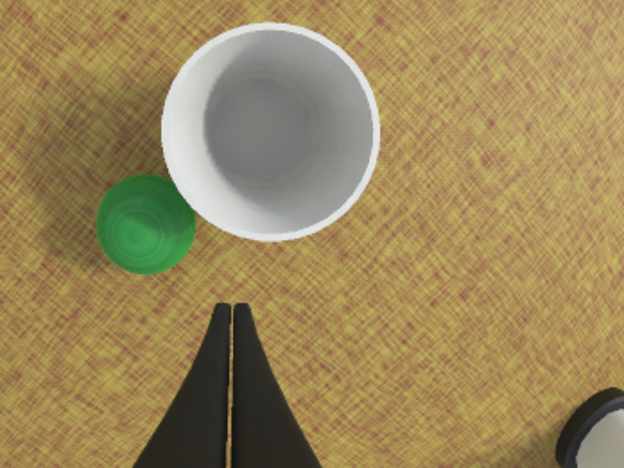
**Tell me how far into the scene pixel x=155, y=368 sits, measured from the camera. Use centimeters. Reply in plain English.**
The camera is separated from pixel x=155, y=368 by 29 centimetres.

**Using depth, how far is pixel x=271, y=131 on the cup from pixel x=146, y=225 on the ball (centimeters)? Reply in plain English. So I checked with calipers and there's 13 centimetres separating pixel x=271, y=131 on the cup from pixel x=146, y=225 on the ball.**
A straight line from pixel x=271, y=131 on the cup to pixel x=146, y=225 on the ball would be 13 centimetres long.

